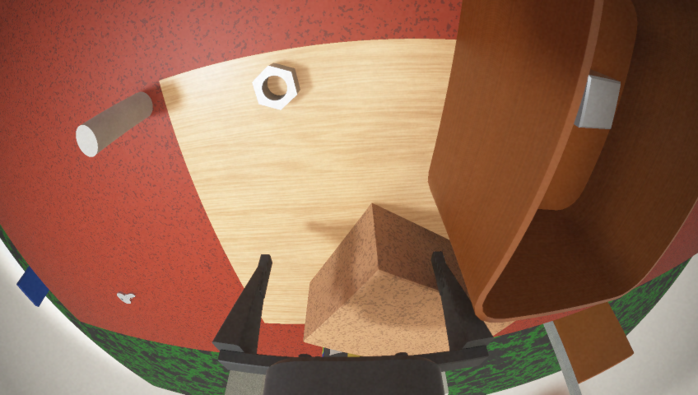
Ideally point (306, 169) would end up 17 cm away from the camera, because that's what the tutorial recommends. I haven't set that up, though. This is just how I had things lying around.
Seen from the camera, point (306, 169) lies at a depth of 16 cm.
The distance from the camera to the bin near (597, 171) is 15 cm.
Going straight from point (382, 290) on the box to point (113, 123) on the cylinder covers 16 cm.
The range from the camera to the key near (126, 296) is 25 cm.
